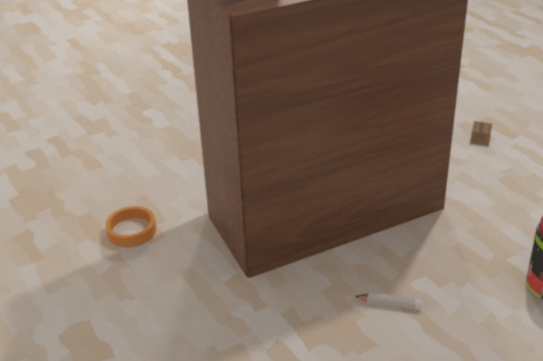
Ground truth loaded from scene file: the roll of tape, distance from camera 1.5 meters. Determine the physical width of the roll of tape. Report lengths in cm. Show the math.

Depth ≈ 150.0 cm (your figure)
Edges: (106, 230), (154, 222)
Size in the image = √((154 - 106)² + (230 - 222)²) = 49 px
Focal length ≈ 770 px
Actual size = depth · size in the image / focal length = 150.0 · 49 / 770 = 9.5 cm
